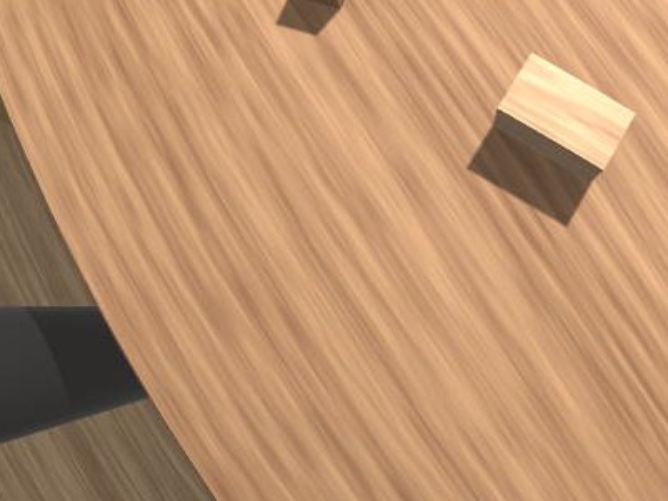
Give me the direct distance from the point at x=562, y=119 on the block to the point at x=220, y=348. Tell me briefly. 16.6 cm or so.
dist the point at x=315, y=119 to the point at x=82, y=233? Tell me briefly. About 11.9 cm.
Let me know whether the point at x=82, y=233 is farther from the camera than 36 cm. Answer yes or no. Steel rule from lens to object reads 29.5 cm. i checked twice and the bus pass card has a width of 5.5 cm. No
